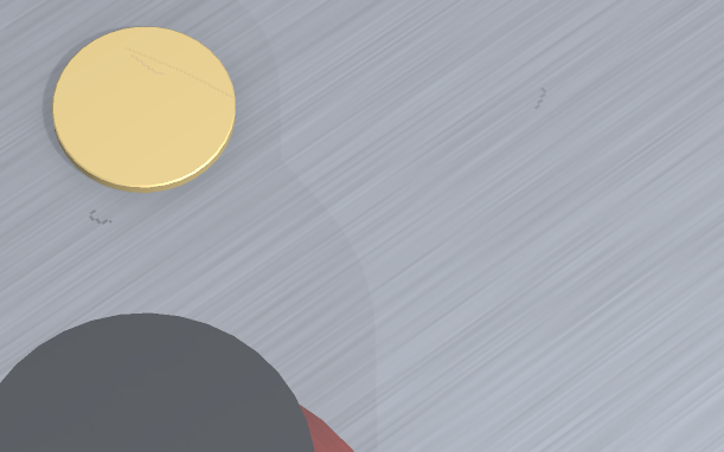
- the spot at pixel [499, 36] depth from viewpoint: 37.5 cm.
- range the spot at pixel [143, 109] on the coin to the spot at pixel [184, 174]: 1.2 cm.
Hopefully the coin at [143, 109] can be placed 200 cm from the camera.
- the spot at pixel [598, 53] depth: 37.4 cm.
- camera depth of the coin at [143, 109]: 36.5 cm.
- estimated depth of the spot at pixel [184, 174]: 36.1 cm.
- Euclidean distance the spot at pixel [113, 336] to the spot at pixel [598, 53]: 15.5 cm.
